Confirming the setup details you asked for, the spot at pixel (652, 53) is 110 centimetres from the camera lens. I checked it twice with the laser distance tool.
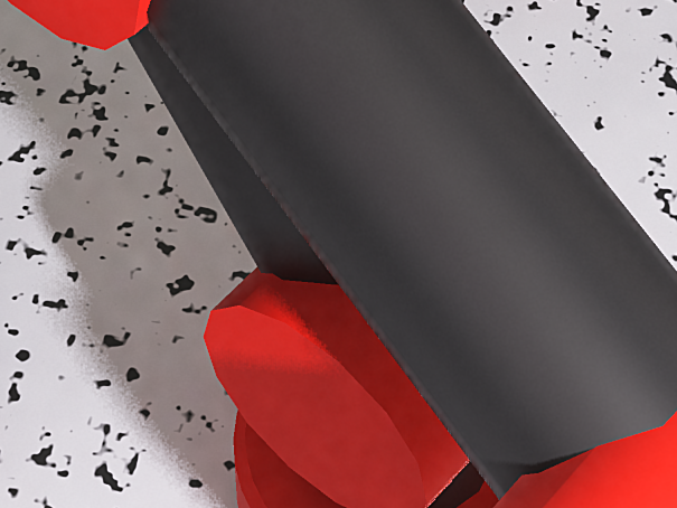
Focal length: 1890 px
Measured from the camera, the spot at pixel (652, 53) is 110 centimetres away.
